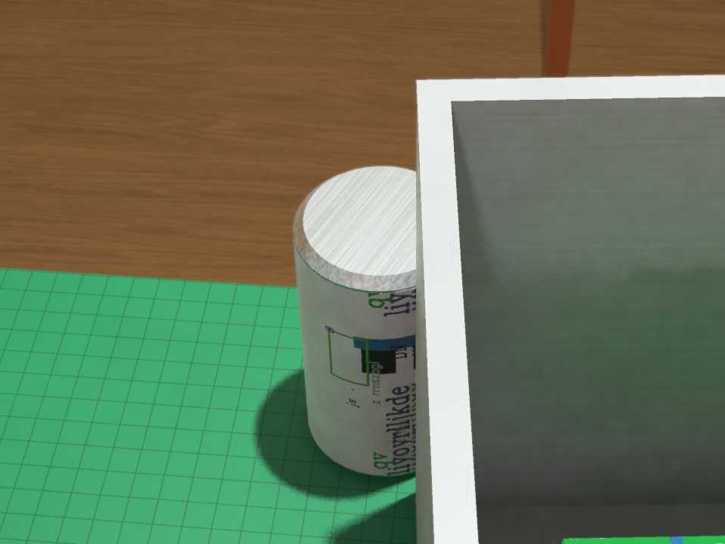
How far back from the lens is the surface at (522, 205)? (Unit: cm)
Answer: 49.1 cm
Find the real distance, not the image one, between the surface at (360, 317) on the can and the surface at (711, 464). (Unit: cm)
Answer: 15.6 cm
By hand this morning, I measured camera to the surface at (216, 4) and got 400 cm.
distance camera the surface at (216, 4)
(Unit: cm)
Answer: 400 cm
